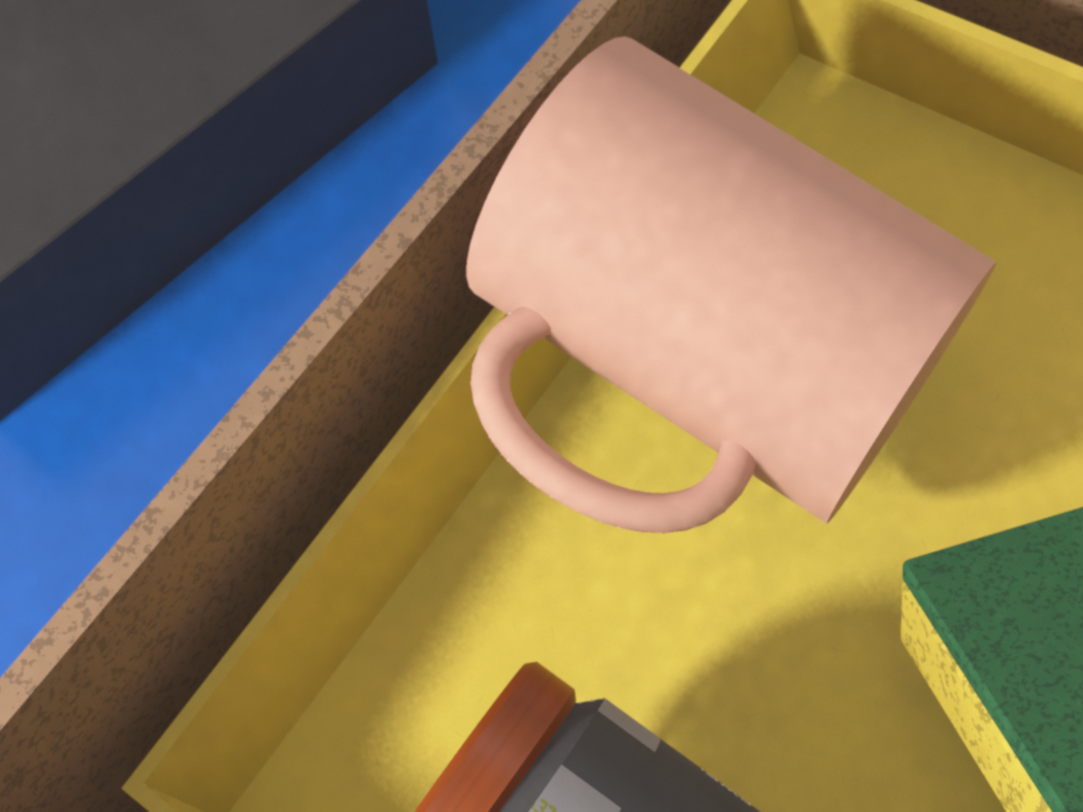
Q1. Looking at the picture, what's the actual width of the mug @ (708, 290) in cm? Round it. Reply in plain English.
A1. 11 cm

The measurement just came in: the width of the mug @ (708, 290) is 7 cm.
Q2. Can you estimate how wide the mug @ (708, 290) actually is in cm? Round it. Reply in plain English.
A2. 7 cm

